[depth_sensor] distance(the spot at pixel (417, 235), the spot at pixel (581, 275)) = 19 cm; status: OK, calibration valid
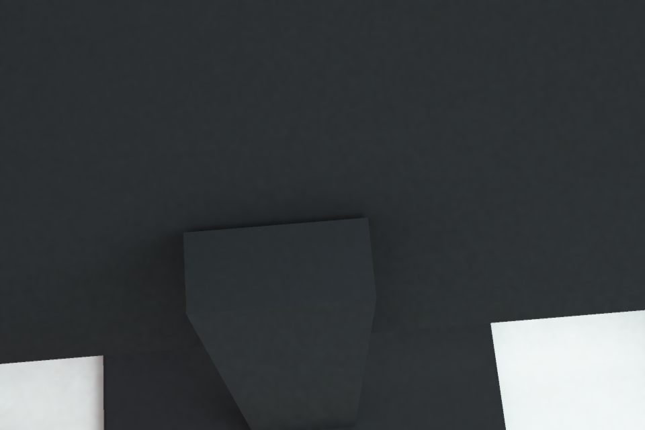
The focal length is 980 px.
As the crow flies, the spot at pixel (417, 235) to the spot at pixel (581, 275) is 19 cm.
